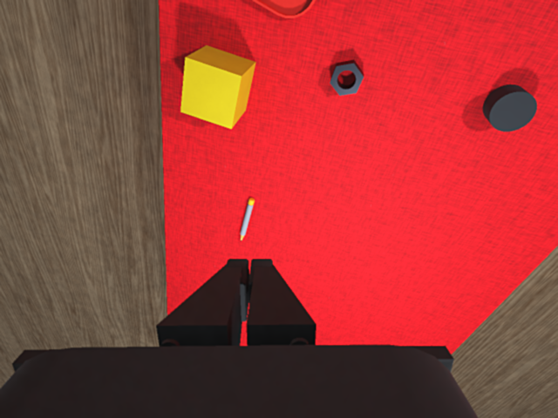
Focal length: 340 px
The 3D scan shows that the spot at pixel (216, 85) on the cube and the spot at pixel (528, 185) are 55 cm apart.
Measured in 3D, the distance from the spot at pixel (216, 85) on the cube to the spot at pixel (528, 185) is 55 cm.
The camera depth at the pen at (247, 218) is 73.6 cm.
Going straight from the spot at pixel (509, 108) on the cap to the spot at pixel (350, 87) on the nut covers 22.8 cm.
